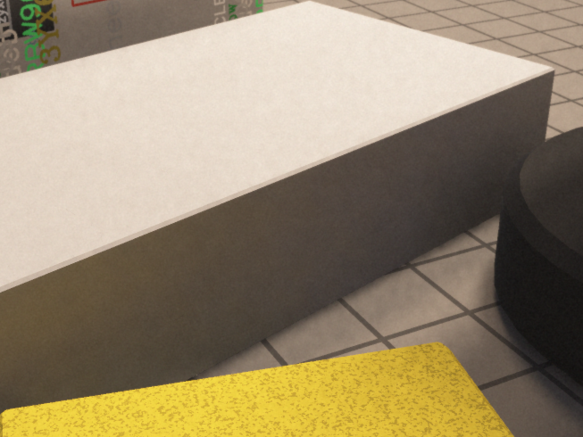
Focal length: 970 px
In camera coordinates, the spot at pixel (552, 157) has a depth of 29.2 centimeters.
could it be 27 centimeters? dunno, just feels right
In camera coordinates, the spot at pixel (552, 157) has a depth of 29.2 centimeters.
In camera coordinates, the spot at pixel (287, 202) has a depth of 25.3 centimeters.
